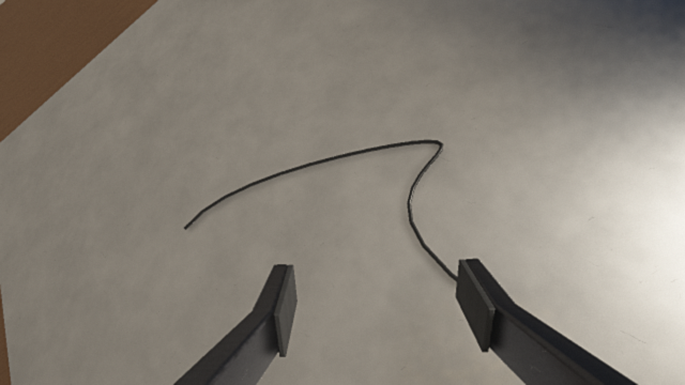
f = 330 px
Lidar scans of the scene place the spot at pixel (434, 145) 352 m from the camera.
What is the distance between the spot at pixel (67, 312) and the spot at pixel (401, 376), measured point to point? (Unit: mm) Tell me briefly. Roughly 452 mm in a straight line.
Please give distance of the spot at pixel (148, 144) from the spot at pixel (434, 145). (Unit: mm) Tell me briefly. That's roughly 424 mm.
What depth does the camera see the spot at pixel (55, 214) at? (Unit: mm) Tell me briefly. The spot at pixel (55, 214) sits about 519 mm away.
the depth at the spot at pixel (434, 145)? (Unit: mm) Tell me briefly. Roughly 352 mm. The 352 m figure must have the wrong number or unit.
